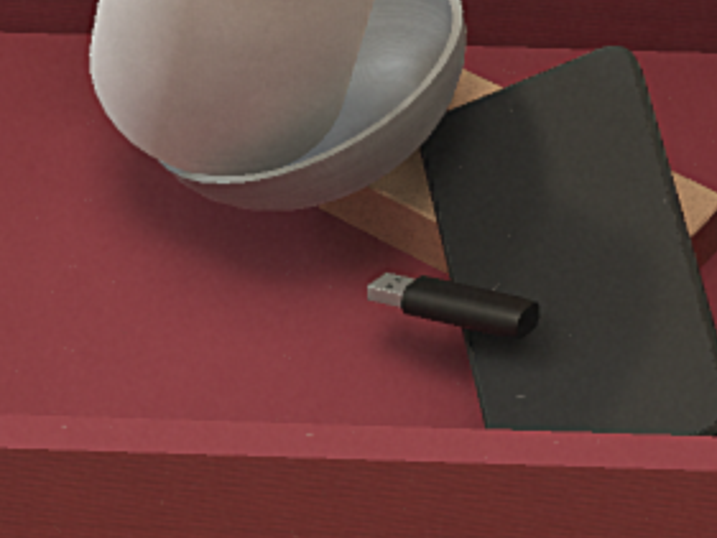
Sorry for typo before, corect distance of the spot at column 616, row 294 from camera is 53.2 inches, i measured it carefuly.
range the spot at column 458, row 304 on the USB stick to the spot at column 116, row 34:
5.7 inches
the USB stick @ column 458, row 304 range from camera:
53.2 inches
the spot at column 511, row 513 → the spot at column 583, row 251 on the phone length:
5.6 inches
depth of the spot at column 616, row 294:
53.2 inches
